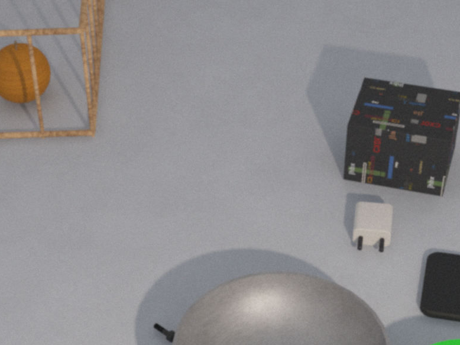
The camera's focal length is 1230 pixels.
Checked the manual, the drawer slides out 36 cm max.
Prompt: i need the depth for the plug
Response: 109.8 cm

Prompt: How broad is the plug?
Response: 3.3 cm

